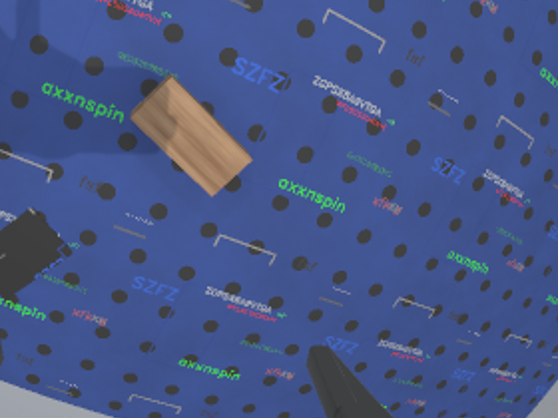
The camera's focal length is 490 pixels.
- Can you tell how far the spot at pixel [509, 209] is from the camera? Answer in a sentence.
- The range from the camera to the spot at pixel [509, 209] is 47.8 cm.
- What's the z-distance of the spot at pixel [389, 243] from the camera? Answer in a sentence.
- The distance from the camera to the spot at pixel [389, 243] is 45.3 cm.
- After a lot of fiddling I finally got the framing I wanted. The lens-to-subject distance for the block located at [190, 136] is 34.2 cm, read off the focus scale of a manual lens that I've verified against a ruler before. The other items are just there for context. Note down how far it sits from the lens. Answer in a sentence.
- Along the camera's viewing axis, the block located at [190, 136] is 34.2 cm out.
